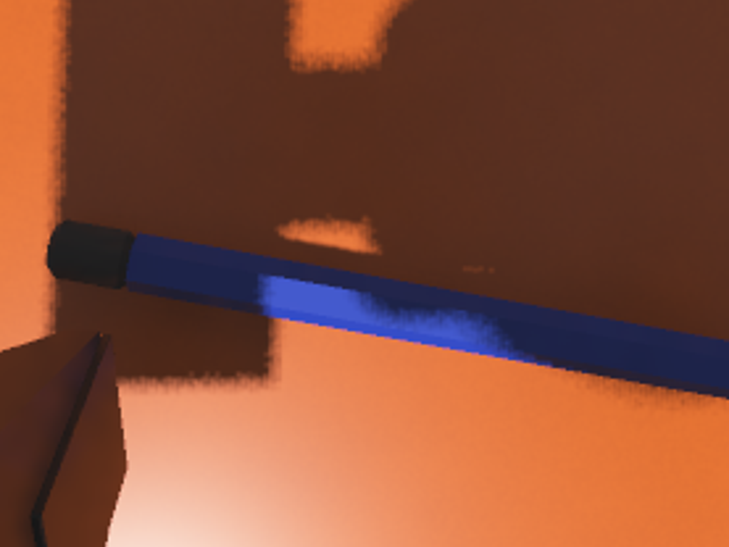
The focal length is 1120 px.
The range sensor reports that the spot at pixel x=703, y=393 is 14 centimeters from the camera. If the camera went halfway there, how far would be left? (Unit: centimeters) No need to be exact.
7 centimeters

